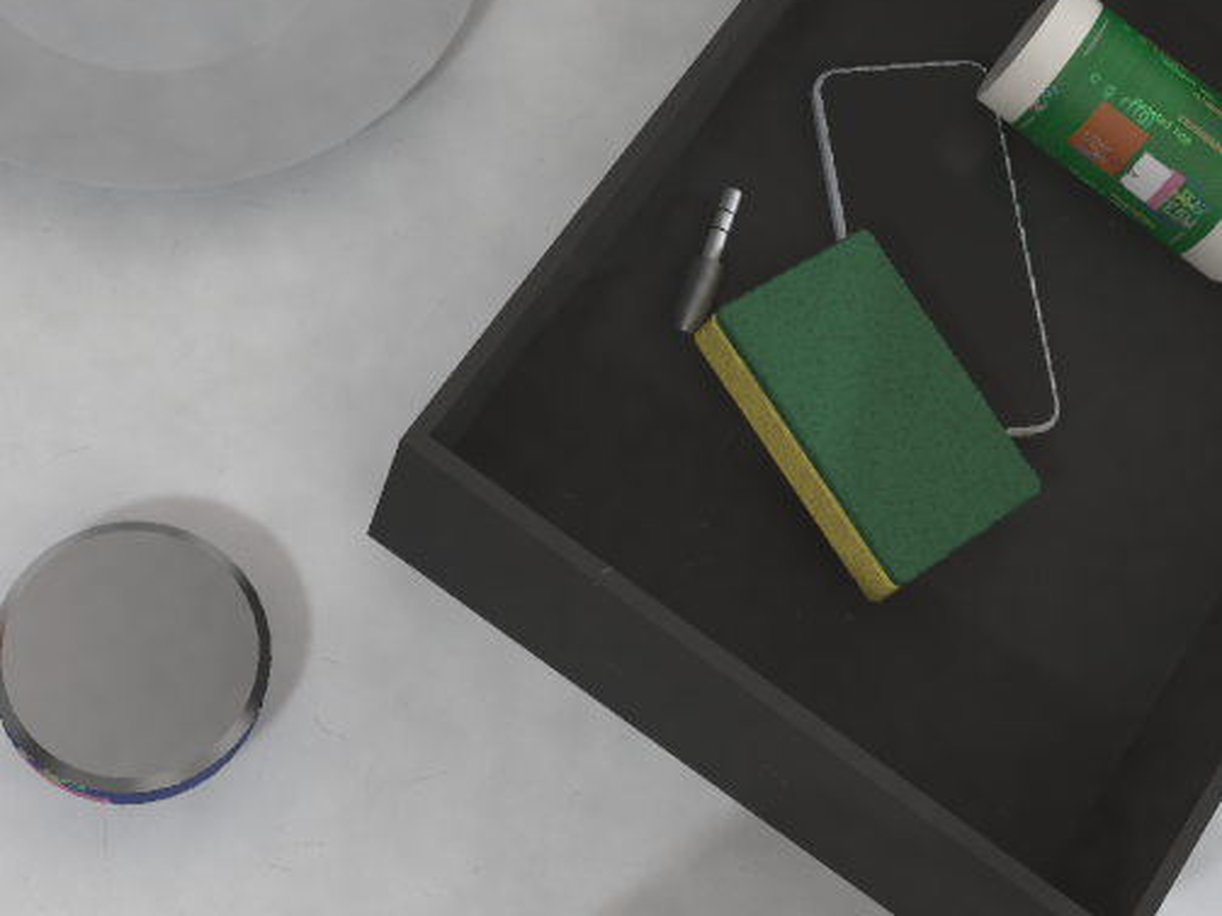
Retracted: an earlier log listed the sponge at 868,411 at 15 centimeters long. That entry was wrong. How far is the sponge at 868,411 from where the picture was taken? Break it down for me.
Physical size ≈ 10.9 cm
Endpoints: (777, 278), (958, 546)
Apparent size = sqrt((958 - 777)^2 + (546 - 278)^2) = 323 px
Focal length ≈ 2570 px
Depth = focal length * physical size / apparent size = 2570 * 10.9 / 323 = 86.7 cm
